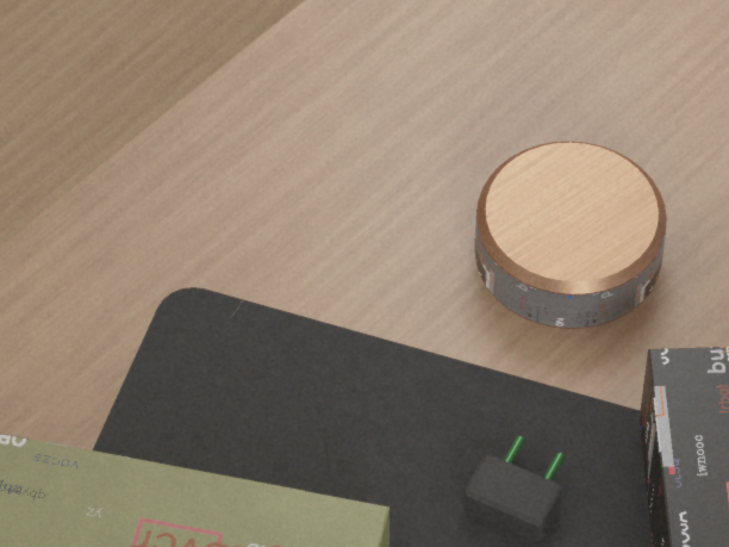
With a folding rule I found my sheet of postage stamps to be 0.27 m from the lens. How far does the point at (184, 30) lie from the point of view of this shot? 2.77 m
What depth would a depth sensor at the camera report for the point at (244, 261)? 1.47 m
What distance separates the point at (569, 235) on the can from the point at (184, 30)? 1.37 m
